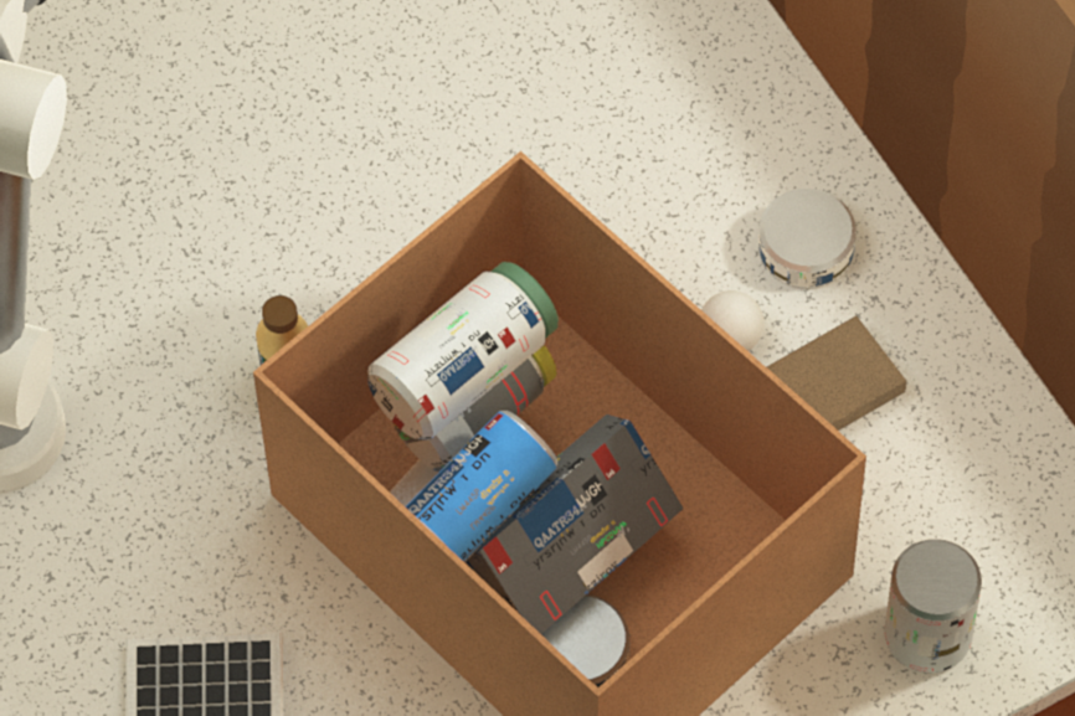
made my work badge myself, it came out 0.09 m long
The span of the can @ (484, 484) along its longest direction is 0.12 m.
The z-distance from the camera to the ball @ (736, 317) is 3.73 m.
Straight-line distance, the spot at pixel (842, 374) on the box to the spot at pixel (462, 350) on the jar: 0.39 m.
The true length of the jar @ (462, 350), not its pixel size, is 0.16 m.
